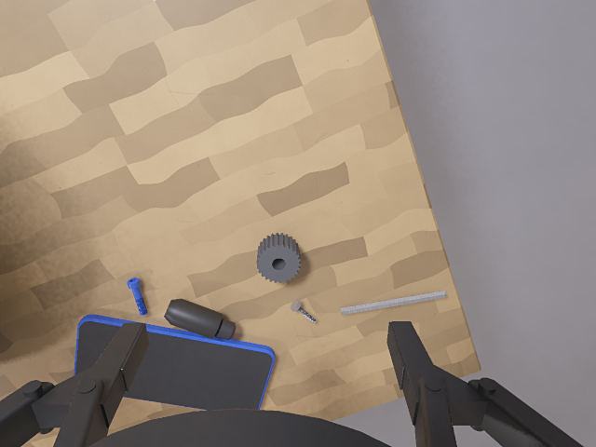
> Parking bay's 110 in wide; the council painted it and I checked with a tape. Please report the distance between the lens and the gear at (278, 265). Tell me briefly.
The camera is 12.2 in from the gear at (278, 265).
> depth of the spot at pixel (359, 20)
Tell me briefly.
Estimated at 10.2 in.
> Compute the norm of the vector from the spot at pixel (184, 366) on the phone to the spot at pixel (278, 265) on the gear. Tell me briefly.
Close to 4.9 in.
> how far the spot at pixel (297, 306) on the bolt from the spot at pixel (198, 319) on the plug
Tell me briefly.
roughly 3 in
